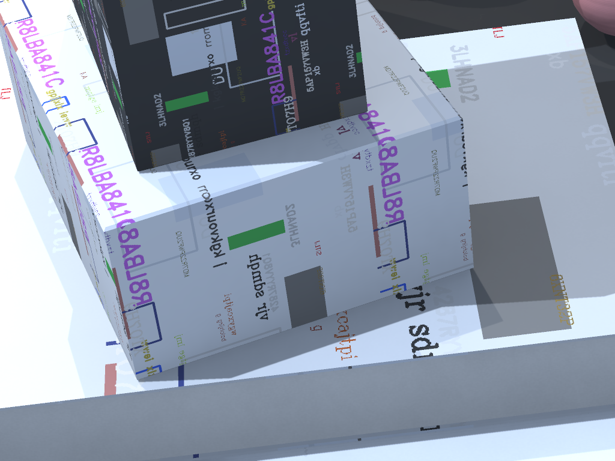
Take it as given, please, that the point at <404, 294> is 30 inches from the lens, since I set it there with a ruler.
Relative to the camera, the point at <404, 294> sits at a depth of 30 inches.
